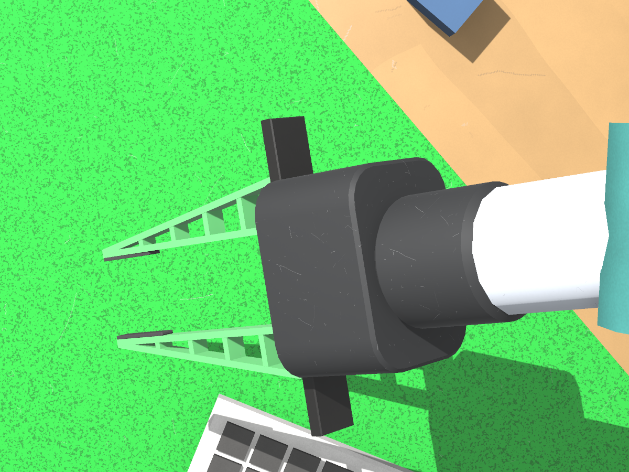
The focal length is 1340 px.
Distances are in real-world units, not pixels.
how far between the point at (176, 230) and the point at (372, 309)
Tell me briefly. roughly 0.131 metres
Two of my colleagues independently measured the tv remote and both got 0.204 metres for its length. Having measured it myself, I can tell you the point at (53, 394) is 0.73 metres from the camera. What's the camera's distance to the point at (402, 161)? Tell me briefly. Depth: 0.497 metres.
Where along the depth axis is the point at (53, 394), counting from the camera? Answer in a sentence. The depth is 0.73 metres.
